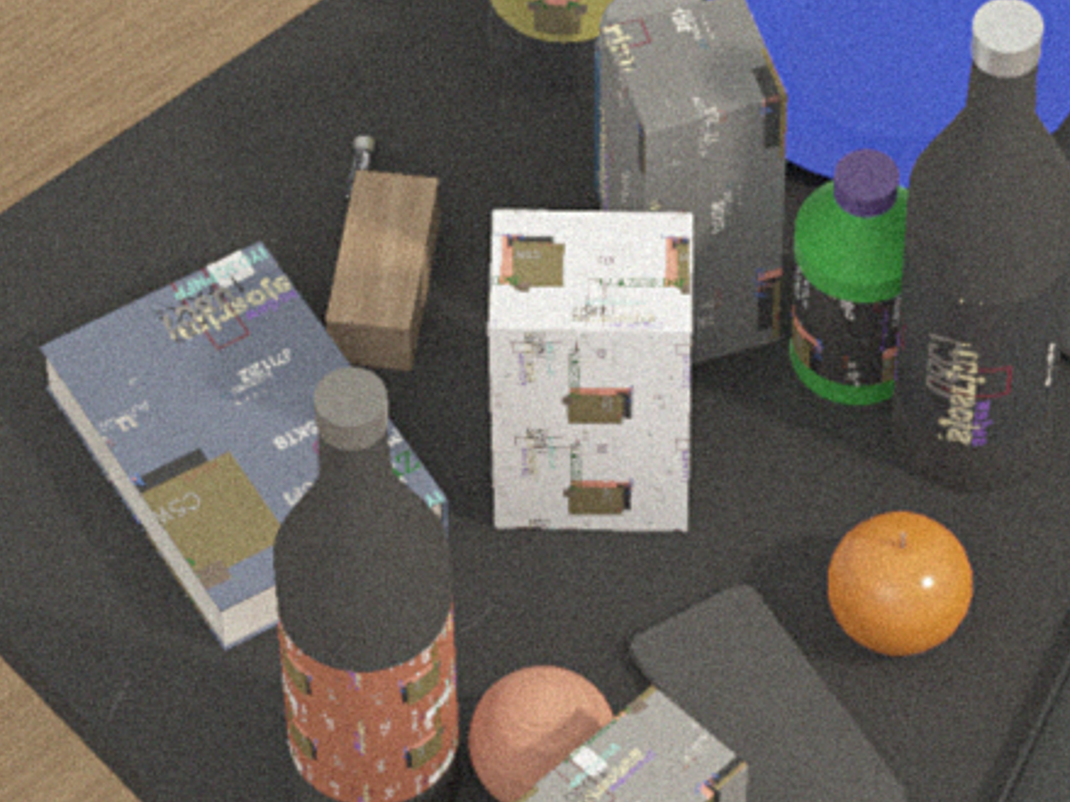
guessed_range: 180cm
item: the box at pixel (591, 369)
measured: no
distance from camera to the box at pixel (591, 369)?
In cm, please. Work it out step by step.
Real size: about 8.9 cm
Edge pixels: (492, 369), (689, 372)
Size in the image = sqrt((689 - 492)^2 + (372 - 369)^2) = 197 px
Focal length: about 5560 px
Depth = focal length * real size / size in the image = 5560 * 8.9 / 197 = 251.2 cm
